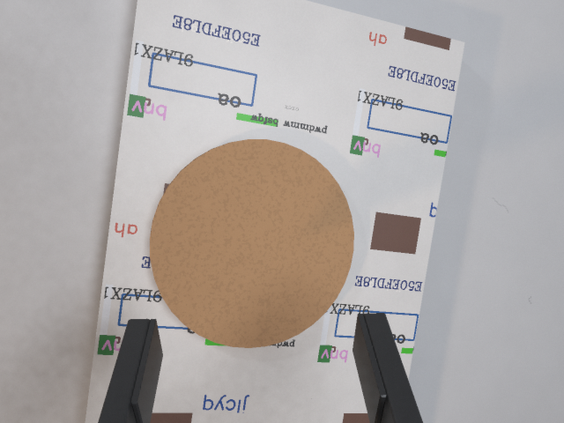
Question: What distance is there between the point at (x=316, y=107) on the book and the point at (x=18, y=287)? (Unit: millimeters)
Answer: 144

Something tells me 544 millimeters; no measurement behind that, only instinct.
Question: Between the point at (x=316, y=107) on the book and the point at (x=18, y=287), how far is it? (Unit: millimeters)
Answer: 144

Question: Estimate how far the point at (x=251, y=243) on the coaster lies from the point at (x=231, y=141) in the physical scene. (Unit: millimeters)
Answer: 43

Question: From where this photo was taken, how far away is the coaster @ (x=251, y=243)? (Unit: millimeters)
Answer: 191

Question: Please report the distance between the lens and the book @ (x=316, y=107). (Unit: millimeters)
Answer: 199

